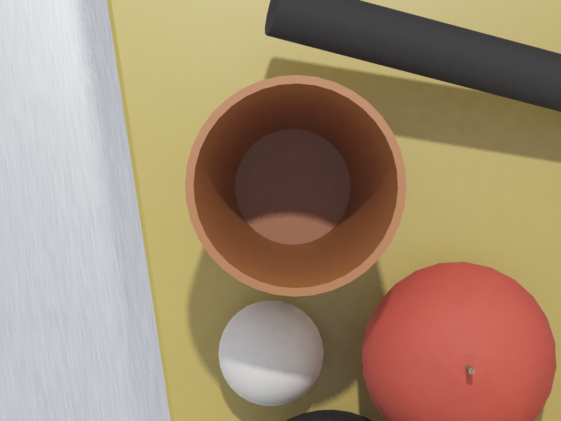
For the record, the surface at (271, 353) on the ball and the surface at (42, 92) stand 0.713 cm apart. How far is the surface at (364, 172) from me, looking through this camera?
~0.638m
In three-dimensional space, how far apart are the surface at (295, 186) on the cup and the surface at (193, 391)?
~0.096m
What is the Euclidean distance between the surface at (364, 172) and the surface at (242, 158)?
~0.063m
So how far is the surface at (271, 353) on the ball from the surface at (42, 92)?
0.713 cm can't be right. It looks like about 0.713m.
